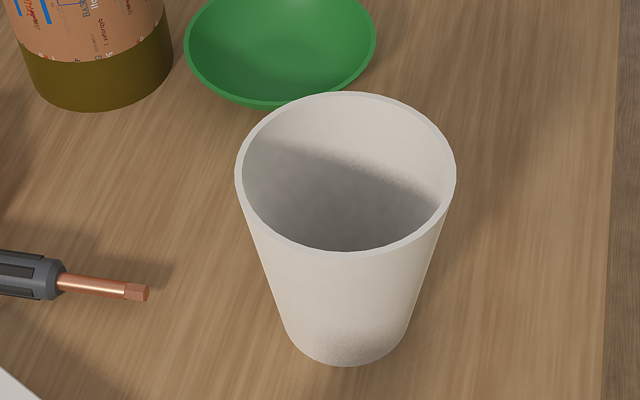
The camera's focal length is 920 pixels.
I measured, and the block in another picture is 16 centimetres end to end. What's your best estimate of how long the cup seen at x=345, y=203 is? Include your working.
Distance from the camera ≈ 41.0 cm
Edge pixels: (289, 336), (373, 94)
Apparent size = √((373 - 289)² + (336 - 94)²) = 256 px
Real size = distance from the camera · apparent size / focal length = 41.0 · 256 / 920 = 11.4 cm
